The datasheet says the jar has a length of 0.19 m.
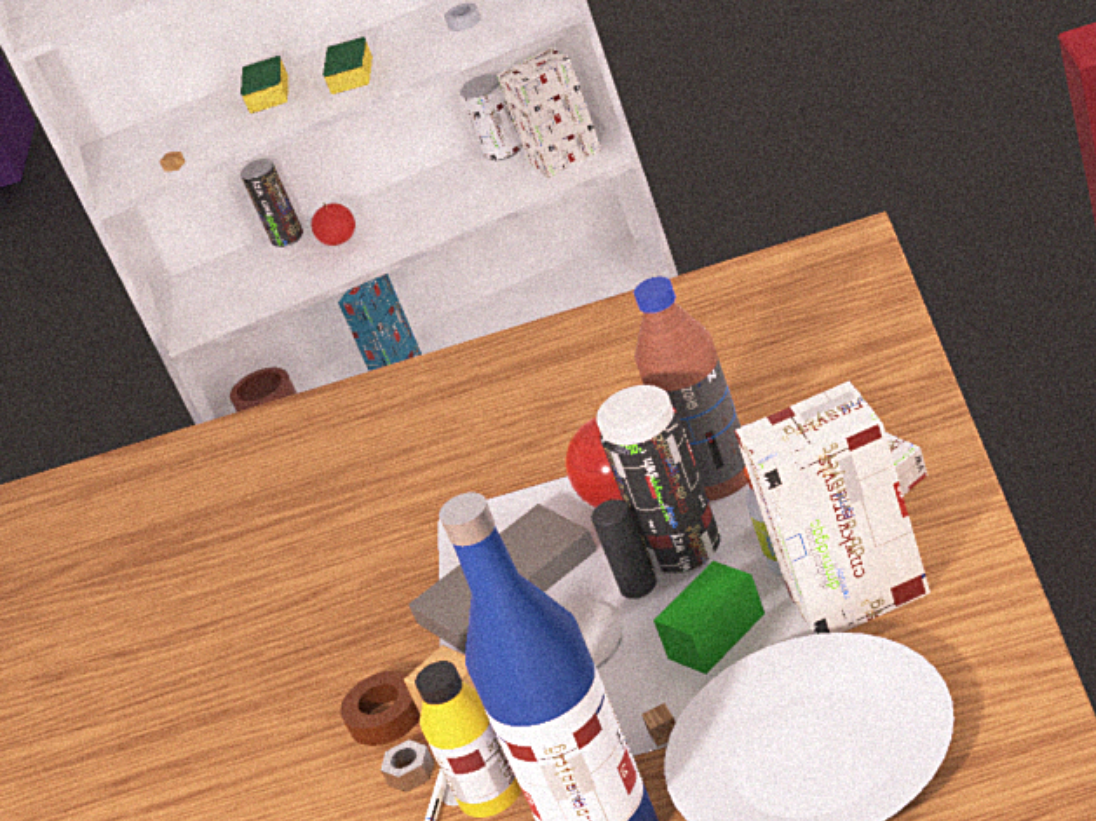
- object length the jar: 0.19 m
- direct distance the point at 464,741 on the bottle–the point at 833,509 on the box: 0.38 m
